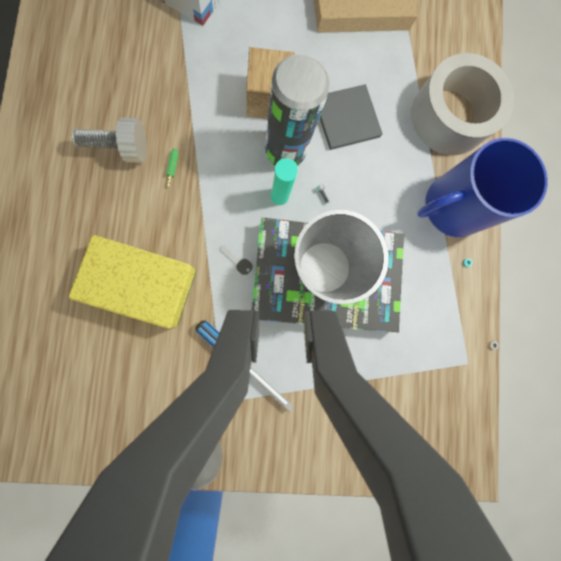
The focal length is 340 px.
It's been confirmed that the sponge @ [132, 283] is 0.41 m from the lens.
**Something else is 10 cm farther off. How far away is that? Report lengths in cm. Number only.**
51

